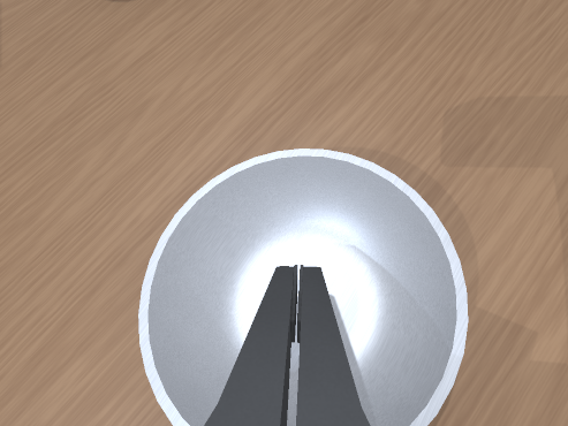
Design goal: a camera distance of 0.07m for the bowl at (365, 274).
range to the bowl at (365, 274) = 0.12m
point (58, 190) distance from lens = 0.17m
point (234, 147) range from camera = 0.16m
